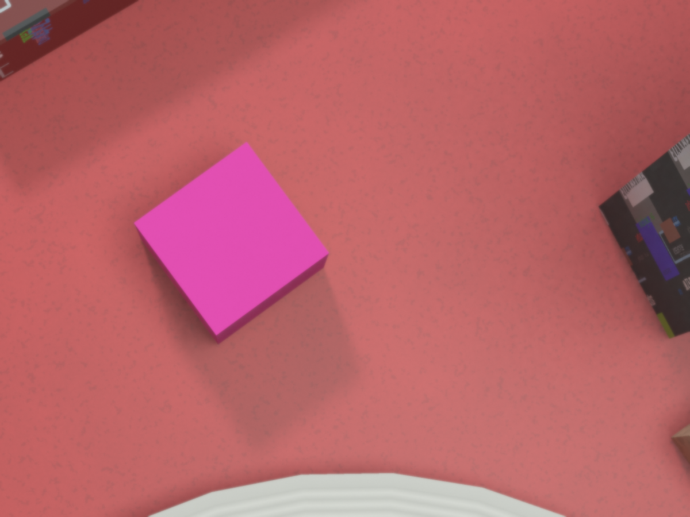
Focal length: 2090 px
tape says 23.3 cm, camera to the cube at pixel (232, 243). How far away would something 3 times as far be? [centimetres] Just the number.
69.9
